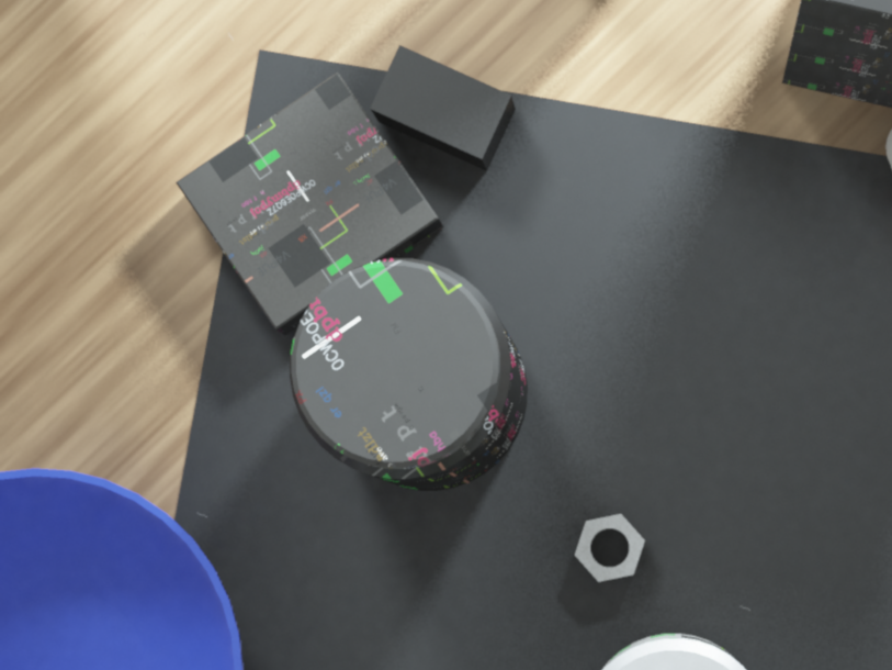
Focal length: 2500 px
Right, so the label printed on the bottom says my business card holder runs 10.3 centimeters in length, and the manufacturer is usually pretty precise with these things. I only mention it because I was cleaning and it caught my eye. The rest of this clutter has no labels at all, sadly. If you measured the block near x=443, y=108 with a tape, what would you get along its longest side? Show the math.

Depth ~ 102.7 cm
Opposite edges: (383, 81), (502, 134)
Apparent span = sqrt((502 - 383)**2 + (134 - 81)**2) = 130 px
Physical span = depth * apparent span / focal length = 102.7 * 130 / 2500 = 5.3 cm
